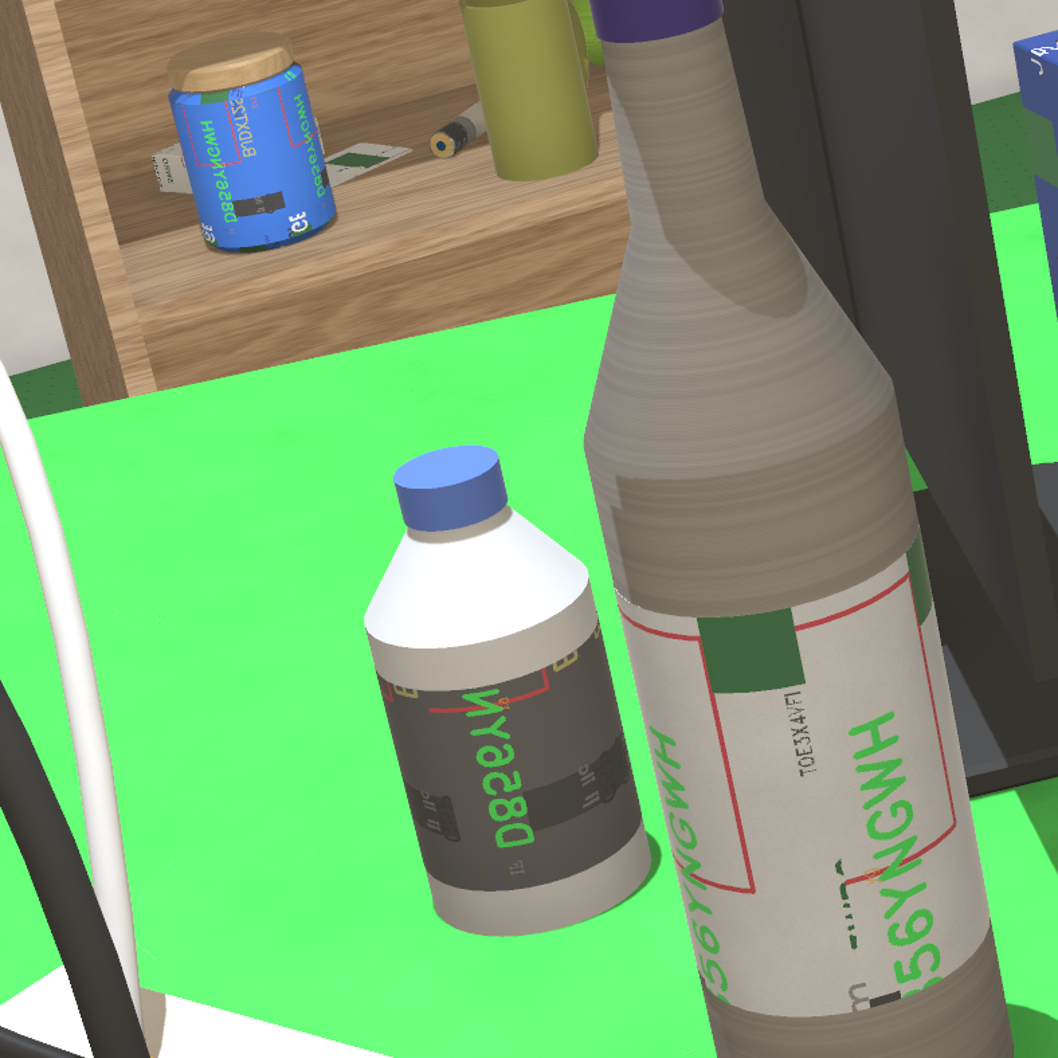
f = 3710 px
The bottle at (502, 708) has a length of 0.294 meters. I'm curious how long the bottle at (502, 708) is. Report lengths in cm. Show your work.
Physical span ≈ 29.4 cm (your figure)
Answer: 29.4 cm
